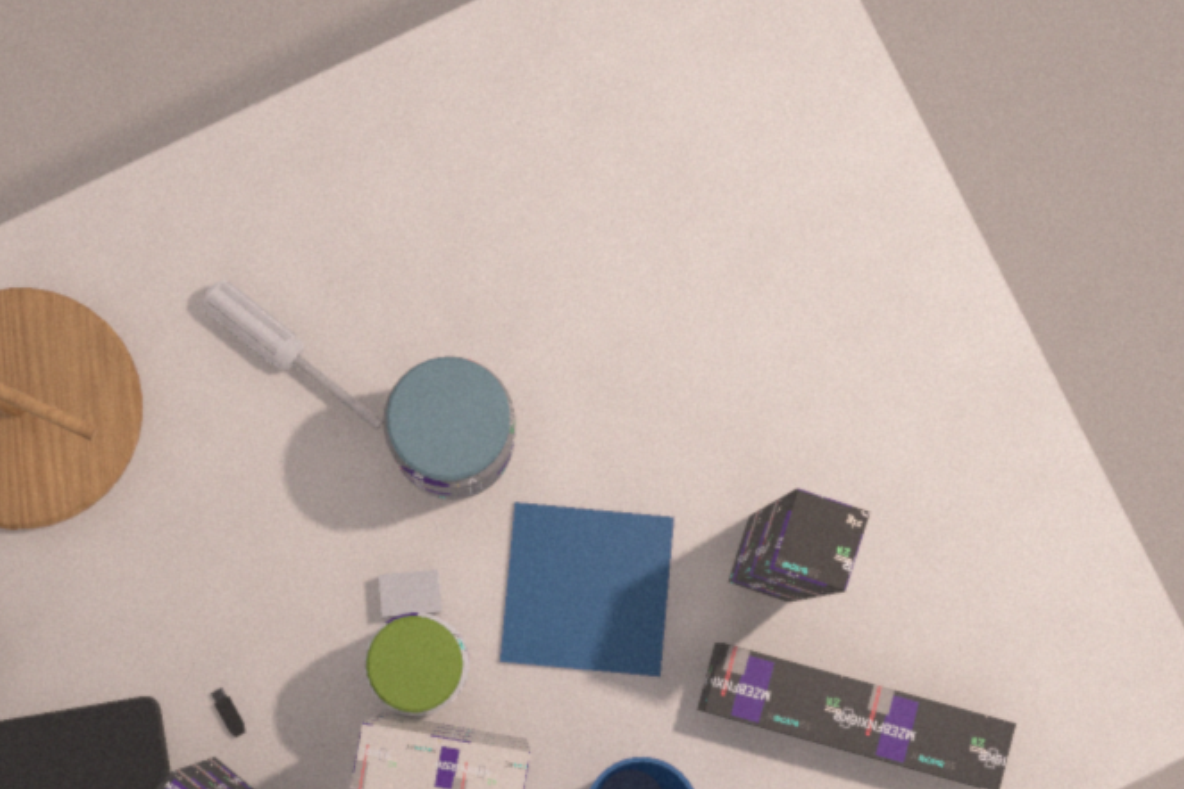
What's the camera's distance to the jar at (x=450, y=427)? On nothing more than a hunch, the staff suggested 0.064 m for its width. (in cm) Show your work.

True size ≈ 7.5 cm
Edge pixels: (384, 428), (513, 428)
Apparent size = 513 - 384 = 129 px
Focal length ≈ 1840 px
Depth = focal length * true size / apparent size = 1840 * 7.5 / 129 = 107.0 cm
